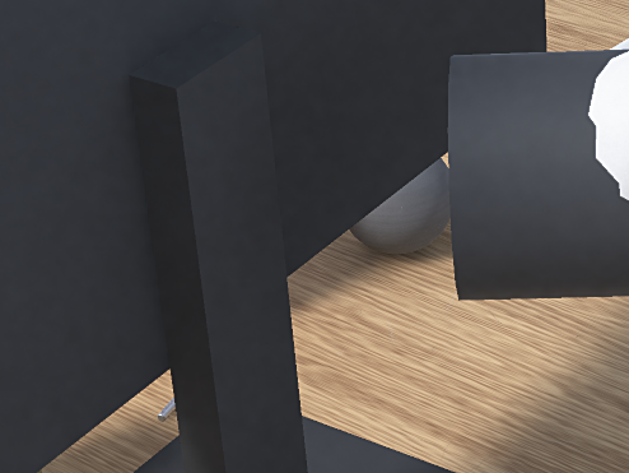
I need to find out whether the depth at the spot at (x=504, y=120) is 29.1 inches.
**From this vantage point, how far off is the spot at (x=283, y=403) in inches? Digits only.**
42

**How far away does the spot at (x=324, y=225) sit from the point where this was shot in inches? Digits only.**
43.5

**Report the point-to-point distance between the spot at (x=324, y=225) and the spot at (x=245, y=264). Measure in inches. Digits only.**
3.9

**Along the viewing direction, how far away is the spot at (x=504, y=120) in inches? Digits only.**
36.6

